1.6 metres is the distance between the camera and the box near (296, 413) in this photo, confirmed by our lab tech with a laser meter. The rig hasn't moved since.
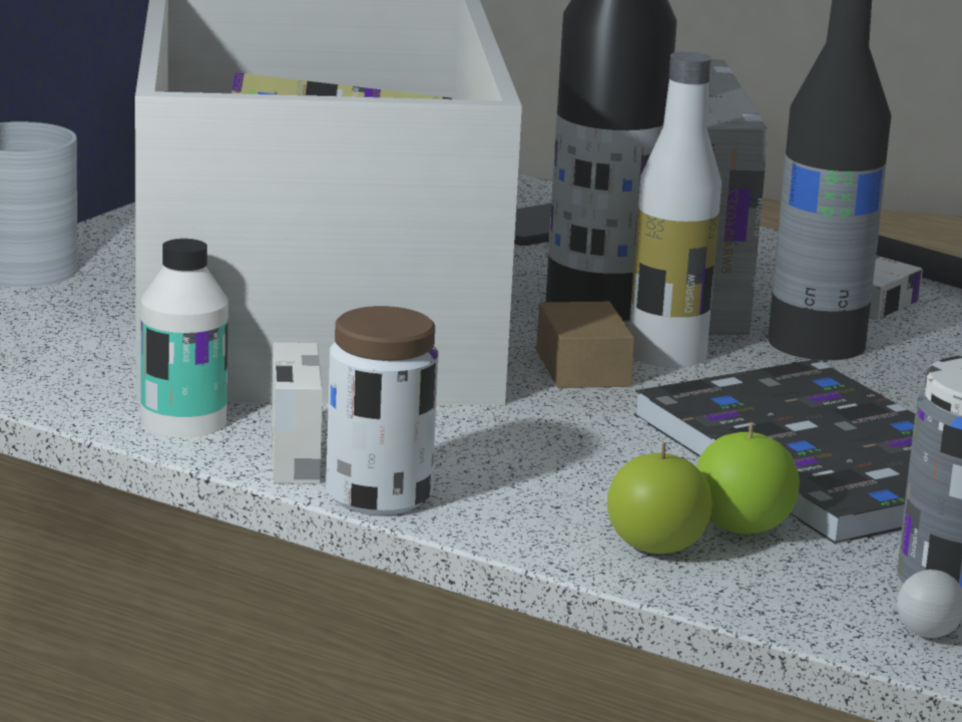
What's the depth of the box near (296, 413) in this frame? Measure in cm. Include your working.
Depth ≈ 160.0 cm (your figure)
So the depth is 160.0 cm.
